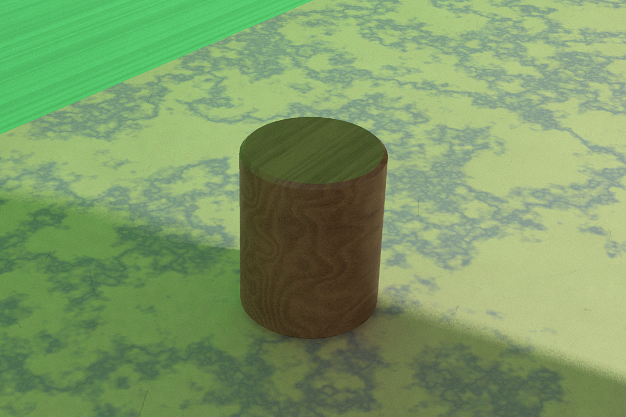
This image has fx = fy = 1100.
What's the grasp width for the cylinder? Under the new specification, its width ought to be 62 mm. 47 mm
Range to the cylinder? 341 mm
